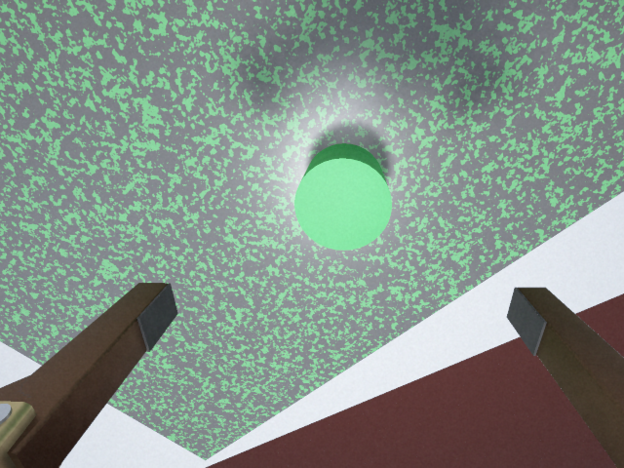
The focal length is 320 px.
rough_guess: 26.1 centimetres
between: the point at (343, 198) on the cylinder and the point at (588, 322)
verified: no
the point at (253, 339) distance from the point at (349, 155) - 18.5 centimetres
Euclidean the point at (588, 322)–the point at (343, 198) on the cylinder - 140.9 centimetres
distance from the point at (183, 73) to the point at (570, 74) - 22.5 centimetres
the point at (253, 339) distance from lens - 28.2 centimetres
